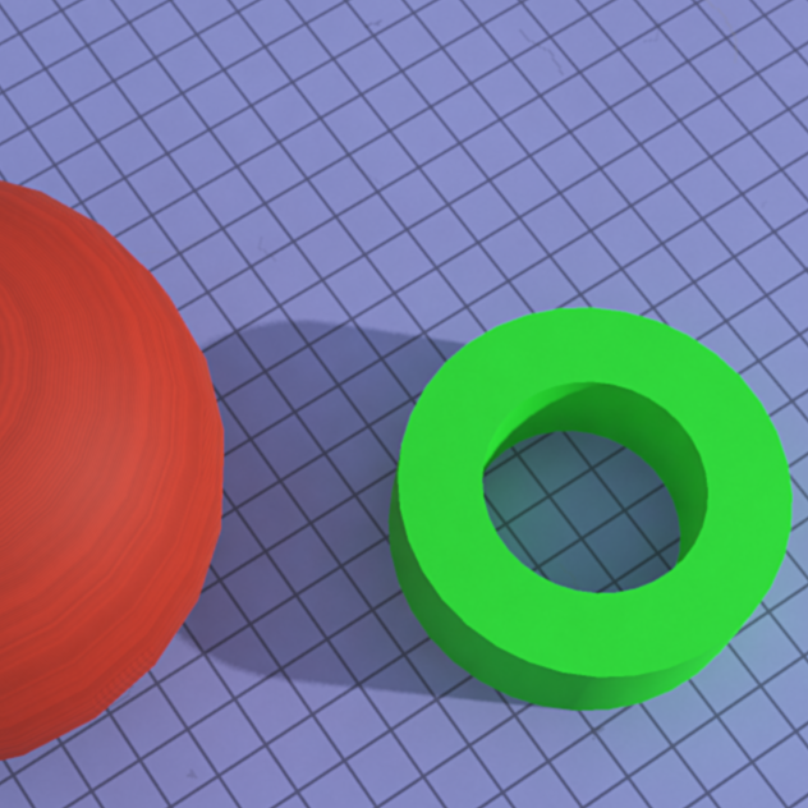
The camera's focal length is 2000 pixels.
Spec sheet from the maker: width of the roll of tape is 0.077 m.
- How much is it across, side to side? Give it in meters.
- 0.077 m
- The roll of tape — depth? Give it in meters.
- 0.41 m
